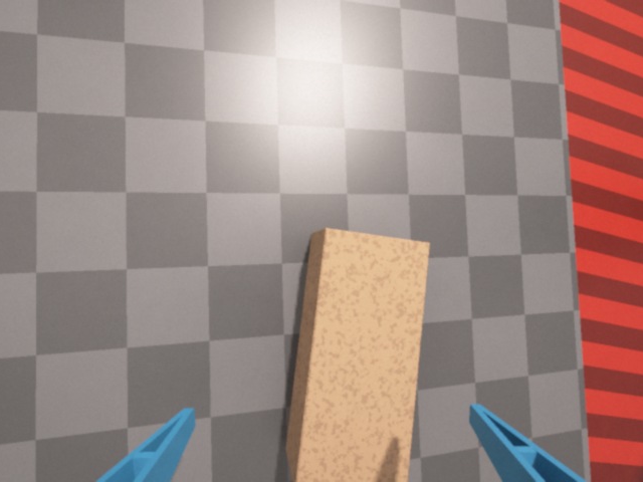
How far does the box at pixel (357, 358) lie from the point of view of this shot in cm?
17.9
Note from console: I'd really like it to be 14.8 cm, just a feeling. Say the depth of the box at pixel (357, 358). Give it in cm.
17.9
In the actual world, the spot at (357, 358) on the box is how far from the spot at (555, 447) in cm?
19
